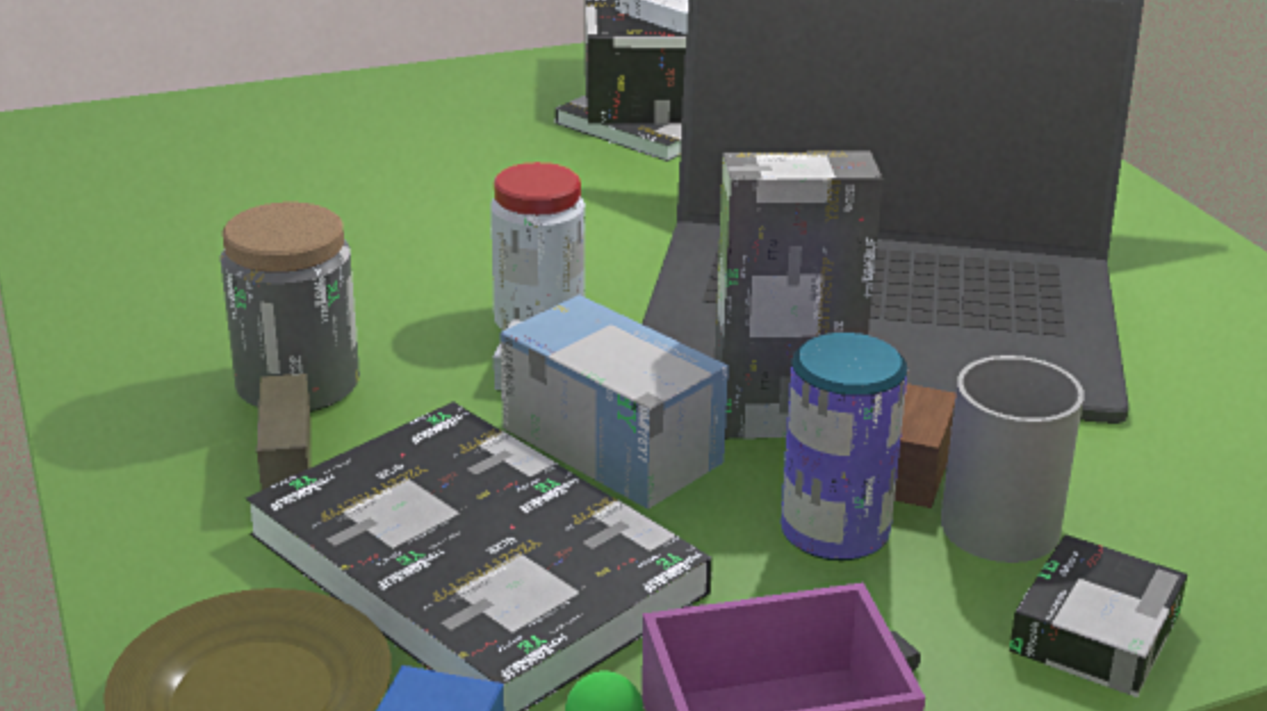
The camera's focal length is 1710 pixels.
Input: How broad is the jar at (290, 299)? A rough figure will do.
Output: 8 centimetres
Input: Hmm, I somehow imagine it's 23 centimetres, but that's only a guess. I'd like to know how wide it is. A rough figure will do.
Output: 8 centimetres
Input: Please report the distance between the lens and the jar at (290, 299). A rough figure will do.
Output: 108 centimetres
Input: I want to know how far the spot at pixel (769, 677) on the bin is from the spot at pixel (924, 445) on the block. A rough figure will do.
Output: 20 centimetres
